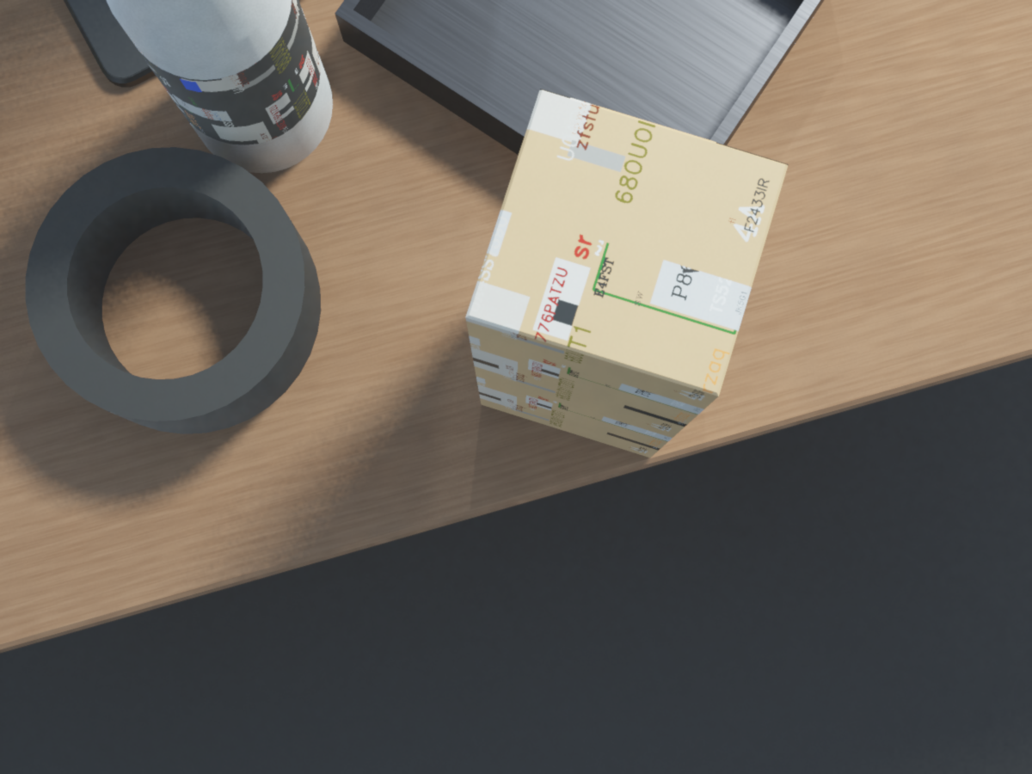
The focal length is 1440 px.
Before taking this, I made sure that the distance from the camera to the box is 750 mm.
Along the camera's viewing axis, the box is 750 mm out.
